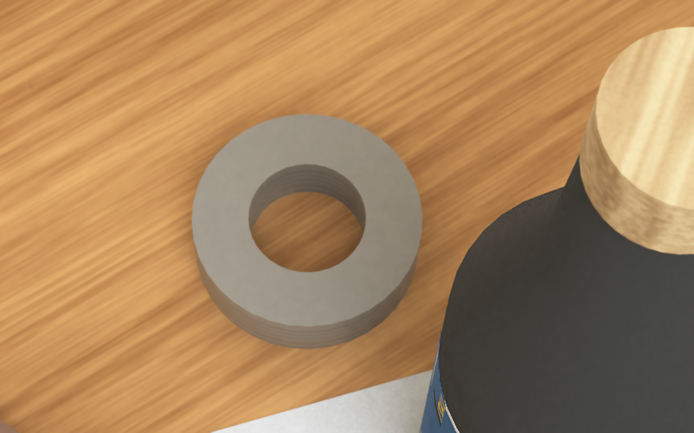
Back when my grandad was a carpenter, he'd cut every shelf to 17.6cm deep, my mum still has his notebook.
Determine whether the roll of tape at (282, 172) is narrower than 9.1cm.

Yes

